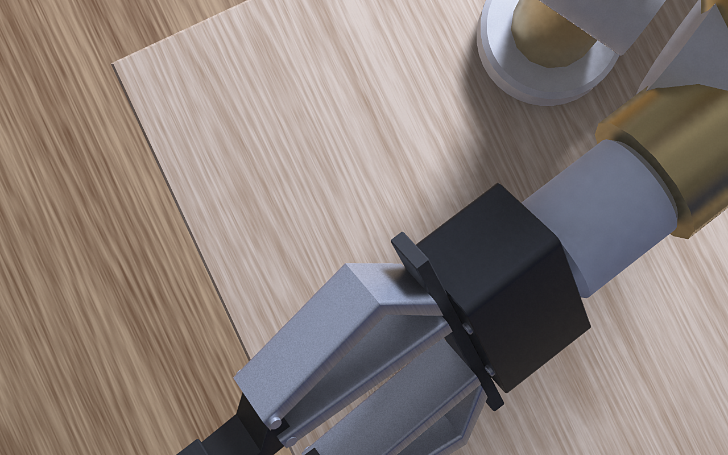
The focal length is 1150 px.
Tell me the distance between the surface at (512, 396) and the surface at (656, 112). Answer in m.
0.403m
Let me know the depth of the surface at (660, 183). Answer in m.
0.444m
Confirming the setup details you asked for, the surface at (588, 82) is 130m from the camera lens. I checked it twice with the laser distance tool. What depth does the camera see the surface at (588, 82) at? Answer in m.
That 130m doesn't fit this picture. I'd estimate 0.797m.
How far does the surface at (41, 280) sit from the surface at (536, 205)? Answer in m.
1.429m
